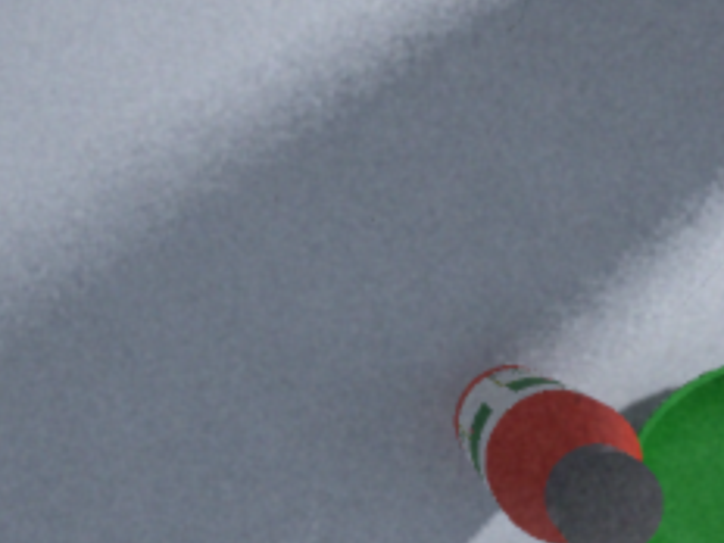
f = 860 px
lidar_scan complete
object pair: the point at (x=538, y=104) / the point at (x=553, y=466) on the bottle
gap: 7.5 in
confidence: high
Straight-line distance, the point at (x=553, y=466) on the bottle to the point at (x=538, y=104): 7.5 in.
